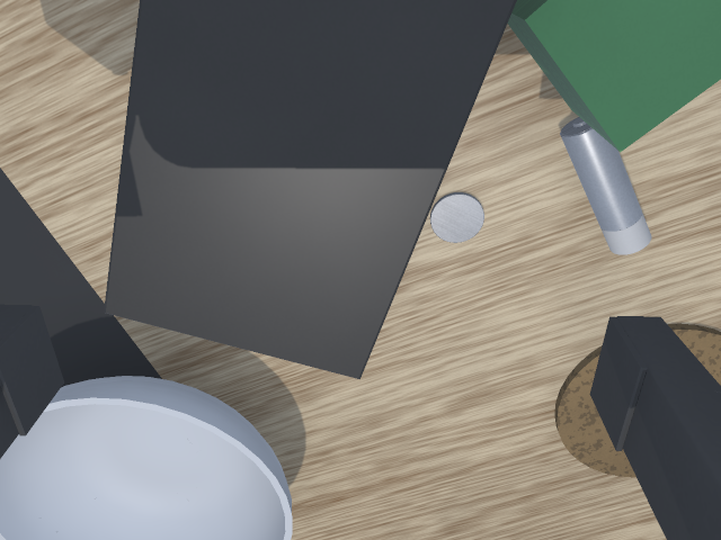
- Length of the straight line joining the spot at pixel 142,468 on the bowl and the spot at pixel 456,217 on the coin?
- 192 mm
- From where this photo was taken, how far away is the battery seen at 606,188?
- 190 mm
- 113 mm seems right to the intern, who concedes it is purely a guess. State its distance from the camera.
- 190 mm
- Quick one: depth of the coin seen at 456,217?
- 210 mm
